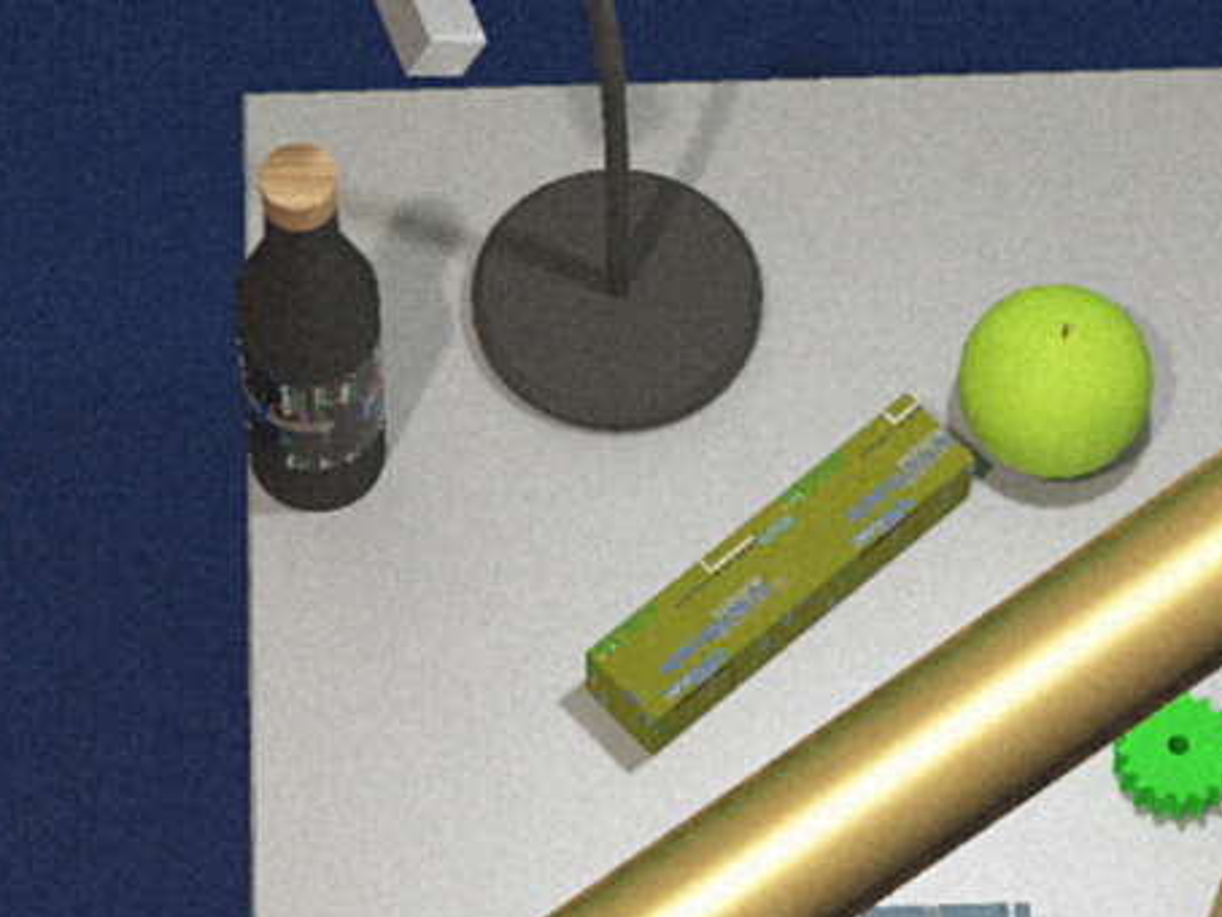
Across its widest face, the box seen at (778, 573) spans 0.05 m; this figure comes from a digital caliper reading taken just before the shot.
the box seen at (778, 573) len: 0.19 m.
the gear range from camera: 2.08 m.
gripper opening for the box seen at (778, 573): 0.05 m.
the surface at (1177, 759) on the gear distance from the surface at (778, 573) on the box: 0.18 m.
